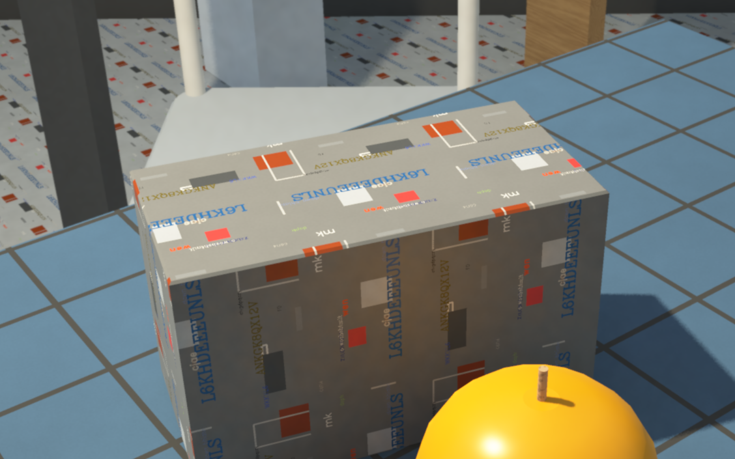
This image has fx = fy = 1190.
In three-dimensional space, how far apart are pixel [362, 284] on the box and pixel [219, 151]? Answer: 1191 mm
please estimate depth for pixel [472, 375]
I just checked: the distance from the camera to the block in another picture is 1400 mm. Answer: 384 mm
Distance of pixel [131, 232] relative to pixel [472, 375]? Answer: 190 mm
